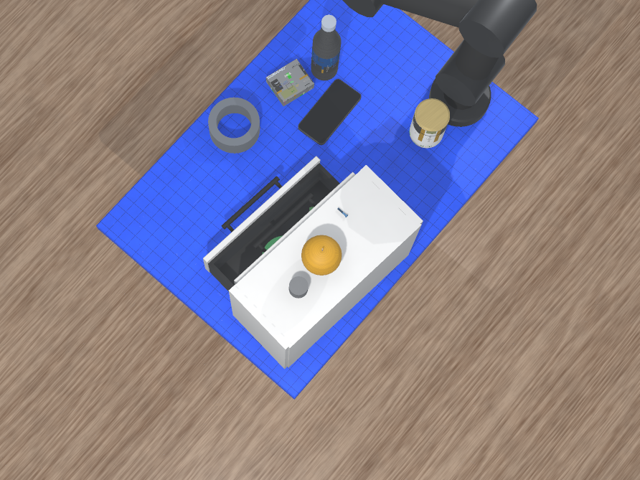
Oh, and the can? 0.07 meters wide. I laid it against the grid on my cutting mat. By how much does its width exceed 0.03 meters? 0.04 meters
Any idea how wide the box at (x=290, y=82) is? 0.08 meters
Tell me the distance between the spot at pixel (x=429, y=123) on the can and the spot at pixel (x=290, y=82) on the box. 0.32 meters
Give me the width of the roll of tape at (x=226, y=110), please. 0.11 meters
